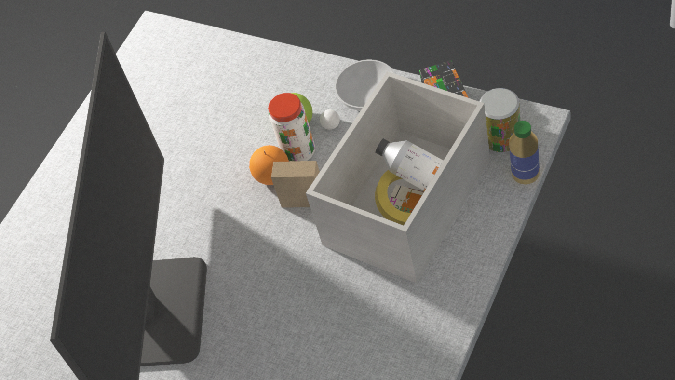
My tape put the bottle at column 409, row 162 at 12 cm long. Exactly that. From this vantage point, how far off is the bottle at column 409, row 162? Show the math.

Physical size: about 12.0 cm (as stated)
Opposite edges: (378, 145), (434, 175)
Size in the image = sqrt((434 - 378)^2 + (175 - 145)^2) = 64 px
Focal length: about 1240 px
Depth = focal length * physical size / size in the image = 1240 * 12.0 / 64 = 232.5 cm
